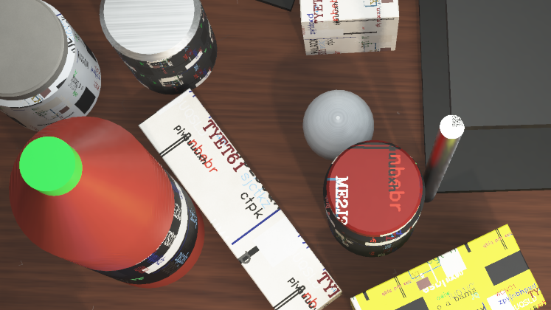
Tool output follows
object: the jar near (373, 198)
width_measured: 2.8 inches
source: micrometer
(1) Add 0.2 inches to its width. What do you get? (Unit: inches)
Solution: 3
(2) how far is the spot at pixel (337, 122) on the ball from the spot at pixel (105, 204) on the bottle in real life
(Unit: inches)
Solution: 10.5
